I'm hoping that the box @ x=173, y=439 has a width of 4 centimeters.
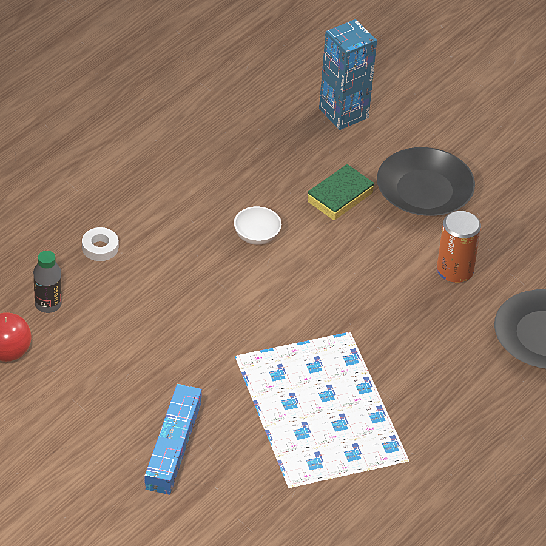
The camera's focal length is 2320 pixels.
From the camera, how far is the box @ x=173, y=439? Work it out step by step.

Physical size ~ 4.8 cm
Opposite edges: (159, 434), (187, 443)
Size in pixels = sqrt((187 - 159)**2 + (443 - 434)**2) = 29 px
Distance from the camera = focal length * physical size / size in pixels = 2320 * 4.8 / 29 = 384.0 cm
